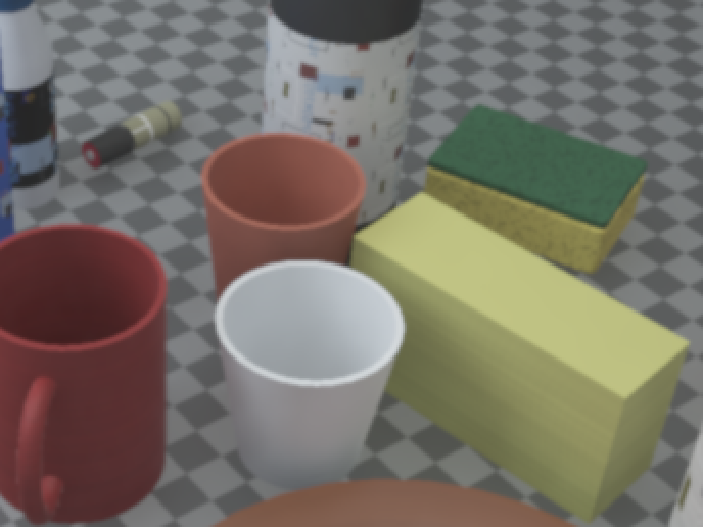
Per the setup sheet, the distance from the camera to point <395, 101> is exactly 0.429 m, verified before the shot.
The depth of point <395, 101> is 0.429 m.
